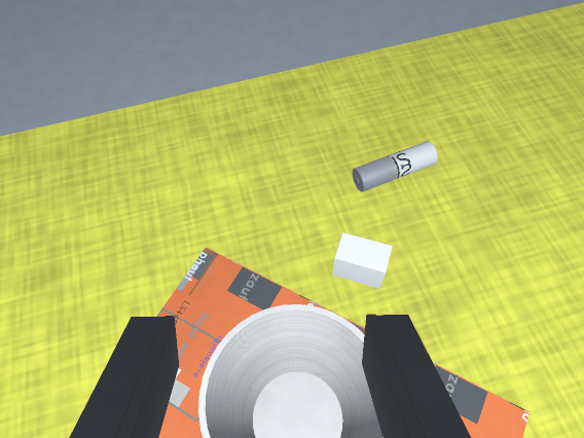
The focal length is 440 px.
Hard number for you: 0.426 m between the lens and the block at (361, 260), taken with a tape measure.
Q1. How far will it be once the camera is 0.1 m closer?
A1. 0.326 m.

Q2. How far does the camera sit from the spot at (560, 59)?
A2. 0.618 m.

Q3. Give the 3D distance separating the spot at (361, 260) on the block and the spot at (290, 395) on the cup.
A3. 0.138 m.

